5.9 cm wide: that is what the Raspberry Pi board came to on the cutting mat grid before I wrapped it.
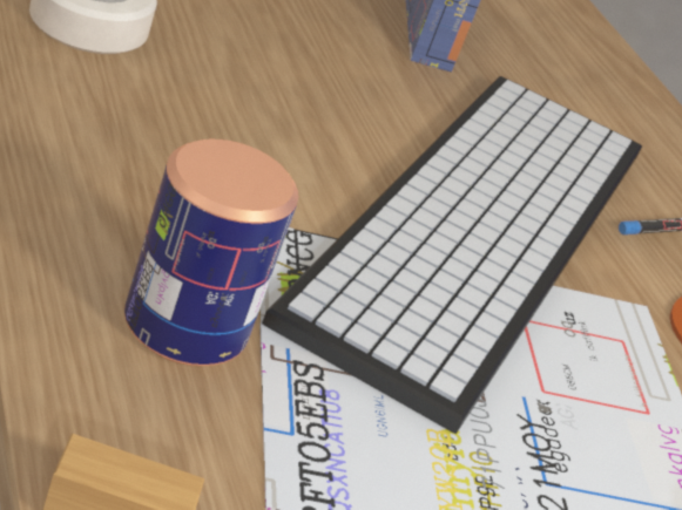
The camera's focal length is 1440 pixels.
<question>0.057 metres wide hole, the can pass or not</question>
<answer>no</answer>
